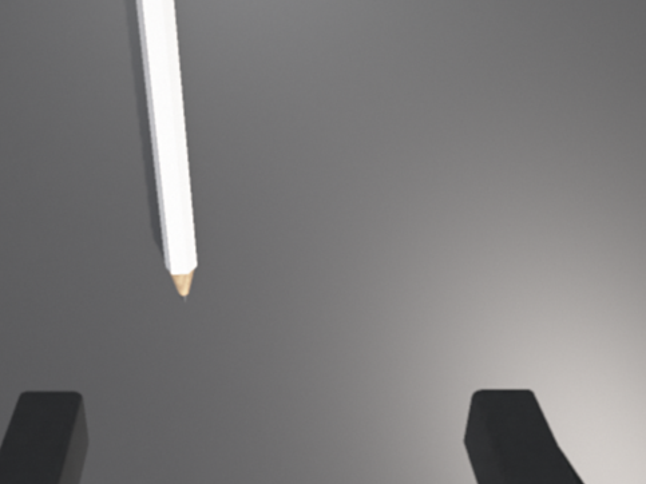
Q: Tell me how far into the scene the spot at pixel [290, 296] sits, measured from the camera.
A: Somewhere near 0.252 meters.
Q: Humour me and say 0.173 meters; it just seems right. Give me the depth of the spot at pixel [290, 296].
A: It's 0.252 meters away.
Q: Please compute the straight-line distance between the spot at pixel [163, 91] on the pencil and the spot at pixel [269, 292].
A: Approximately 0.077 meters.
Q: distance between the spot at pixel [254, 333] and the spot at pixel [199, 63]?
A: approx 0.093 meters
